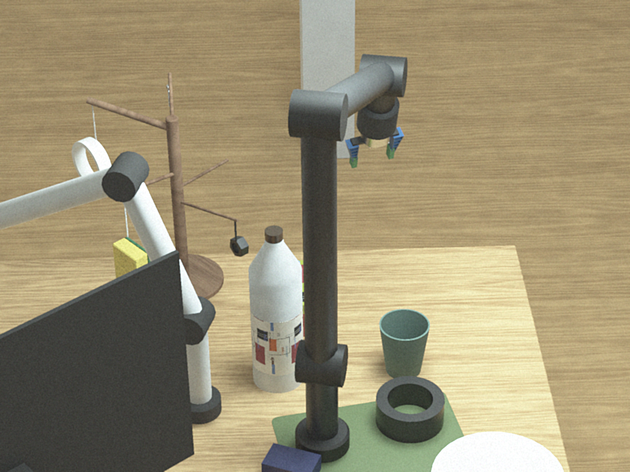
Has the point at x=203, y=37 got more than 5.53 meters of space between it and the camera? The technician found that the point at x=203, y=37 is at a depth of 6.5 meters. Yes
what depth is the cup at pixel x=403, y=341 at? 3.32 meters
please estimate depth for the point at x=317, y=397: 3.12 meters
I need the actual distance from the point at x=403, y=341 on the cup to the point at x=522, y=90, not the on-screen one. 2.97 meters
